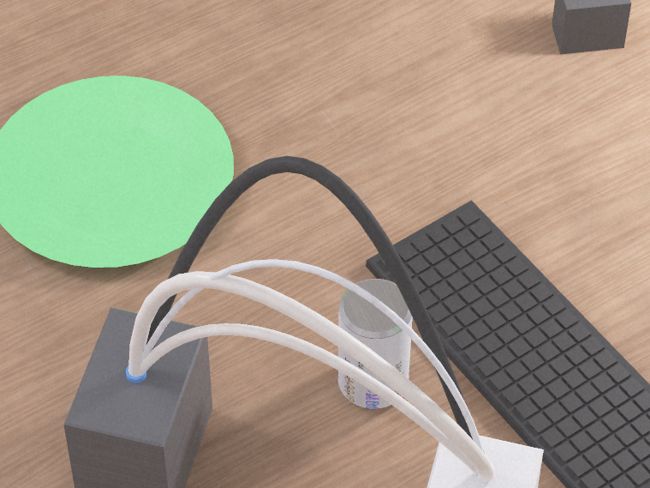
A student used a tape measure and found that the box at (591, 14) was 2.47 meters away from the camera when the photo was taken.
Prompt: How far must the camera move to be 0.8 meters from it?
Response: 1.67 meters.

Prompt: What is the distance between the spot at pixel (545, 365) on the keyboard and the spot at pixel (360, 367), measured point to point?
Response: ~0.21 meters.

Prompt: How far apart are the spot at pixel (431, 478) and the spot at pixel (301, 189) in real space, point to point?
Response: ~0.48 meters.

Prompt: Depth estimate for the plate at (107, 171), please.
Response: ~2.4 meters.

